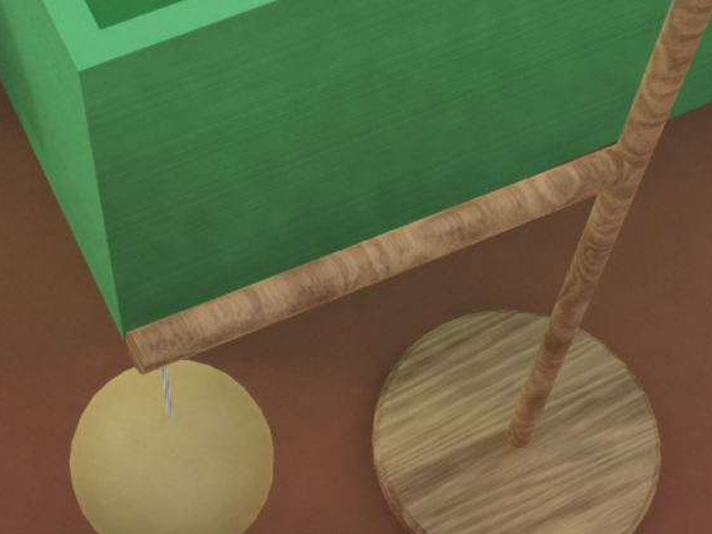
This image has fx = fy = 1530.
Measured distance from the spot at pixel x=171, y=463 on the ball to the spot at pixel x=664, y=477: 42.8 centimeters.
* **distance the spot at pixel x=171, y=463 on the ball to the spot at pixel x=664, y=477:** 42.8 centimeters
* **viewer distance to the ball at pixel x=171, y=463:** 63.8 centimeters
